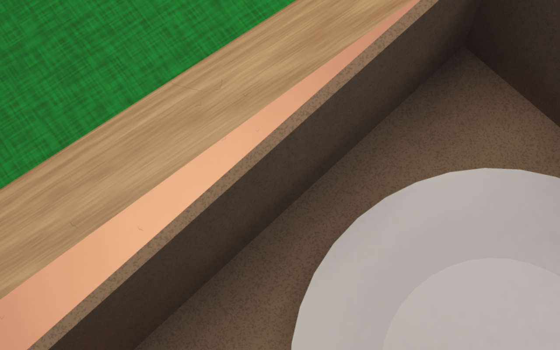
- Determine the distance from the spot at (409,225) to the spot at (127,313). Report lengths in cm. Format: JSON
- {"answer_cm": 18.1}
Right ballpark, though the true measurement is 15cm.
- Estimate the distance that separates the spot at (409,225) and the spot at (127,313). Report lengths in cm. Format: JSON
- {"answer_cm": 15}
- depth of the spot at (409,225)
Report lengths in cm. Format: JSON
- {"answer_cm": 42.8}
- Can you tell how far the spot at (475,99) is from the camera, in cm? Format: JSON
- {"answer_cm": 46.4}
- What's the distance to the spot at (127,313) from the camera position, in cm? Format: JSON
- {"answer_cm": 36.9}
